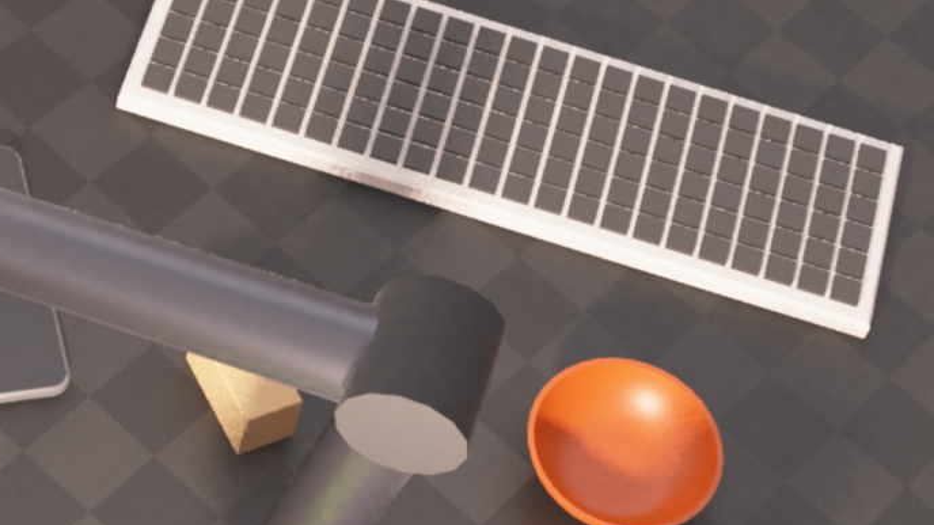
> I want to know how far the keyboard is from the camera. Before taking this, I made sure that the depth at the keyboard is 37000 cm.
It looks closer to 160 cm, so I'd double-check that 37000 cm.
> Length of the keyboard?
approx. 43 cm
